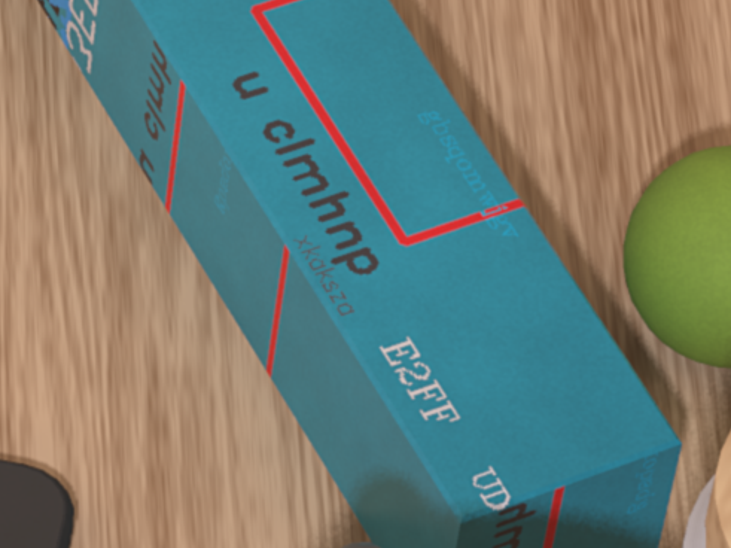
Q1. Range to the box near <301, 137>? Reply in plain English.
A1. About 113.6 centimeters from the camera.

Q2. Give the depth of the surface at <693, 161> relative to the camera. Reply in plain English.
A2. The surface at <693, 161> sits about 114.5 centimeters away.

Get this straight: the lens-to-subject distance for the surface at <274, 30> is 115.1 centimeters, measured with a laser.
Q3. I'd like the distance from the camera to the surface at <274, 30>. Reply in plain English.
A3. It's 115.1 centimeters away.

